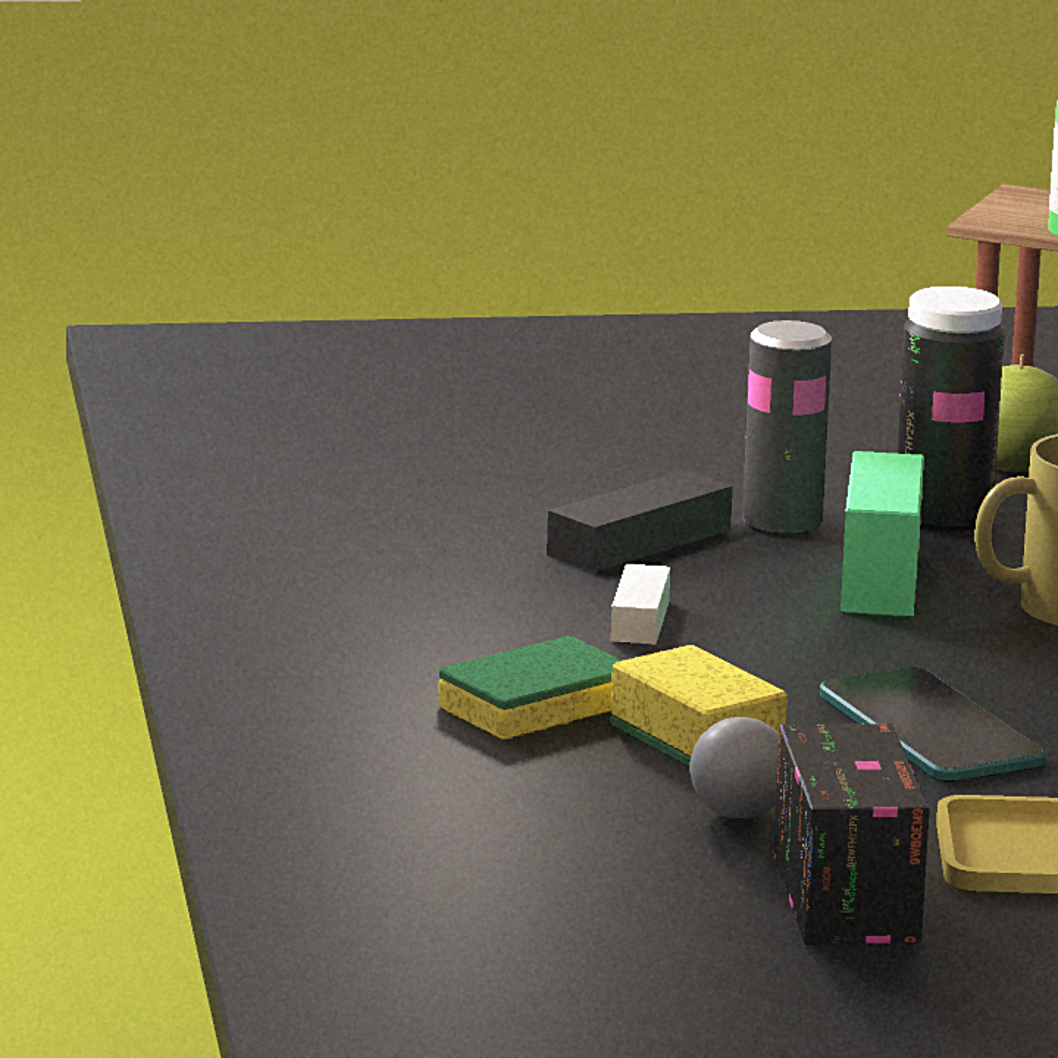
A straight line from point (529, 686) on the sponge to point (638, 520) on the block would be 0.3 m long.
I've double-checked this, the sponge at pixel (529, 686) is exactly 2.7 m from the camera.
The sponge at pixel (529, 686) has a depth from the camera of 2.7 m.
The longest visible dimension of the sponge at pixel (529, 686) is 0.1 m.
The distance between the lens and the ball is 2.6 m.
